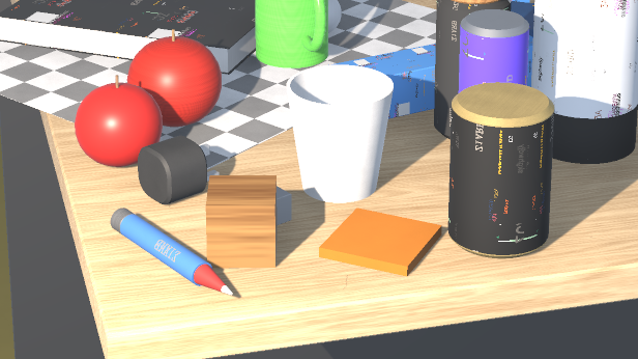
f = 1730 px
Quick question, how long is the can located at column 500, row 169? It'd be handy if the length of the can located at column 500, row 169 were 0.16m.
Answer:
0.13m
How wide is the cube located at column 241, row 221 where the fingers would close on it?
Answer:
0.05m
